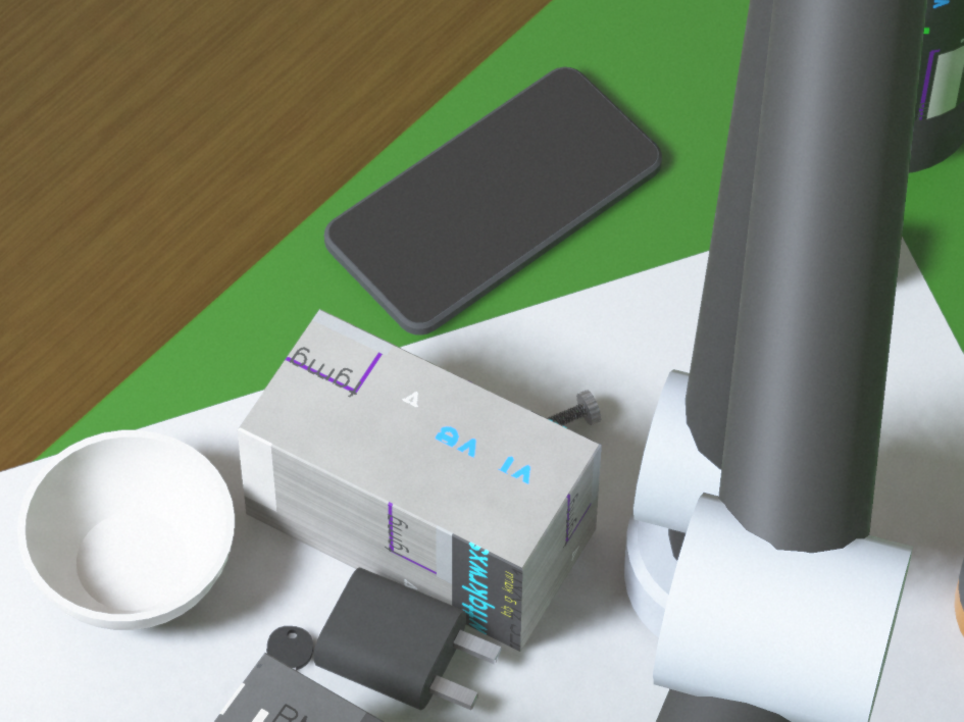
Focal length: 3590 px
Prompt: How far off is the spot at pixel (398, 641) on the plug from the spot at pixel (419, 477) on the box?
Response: 0.2 feet

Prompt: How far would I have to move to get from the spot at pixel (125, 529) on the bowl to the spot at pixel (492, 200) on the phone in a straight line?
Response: 0.7 feet

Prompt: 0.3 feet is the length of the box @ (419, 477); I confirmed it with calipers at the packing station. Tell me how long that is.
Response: 0.3 feet

